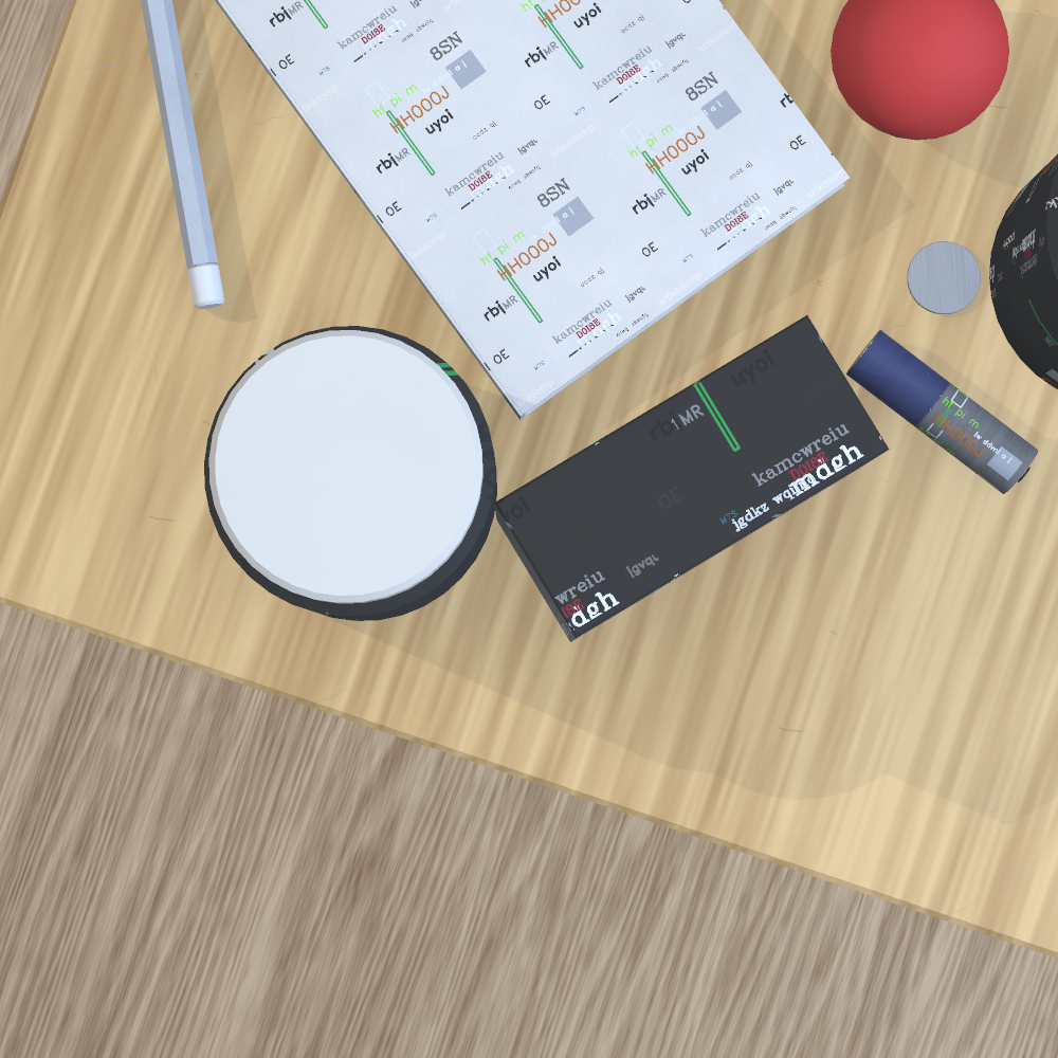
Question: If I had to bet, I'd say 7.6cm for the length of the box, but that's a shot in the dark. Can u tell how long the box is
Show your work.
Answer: Distance ≈ 82.6 cm
Edge pixels: (529, 574), (847, 383)
Apparent size = √((847 - 529)² + (574 - 383)²) = 371 px
Focal length ≈ 2790 px
Actual size = distance × apparent size / focal length = 82.6 × 371 / 2790 = 11.0 cm
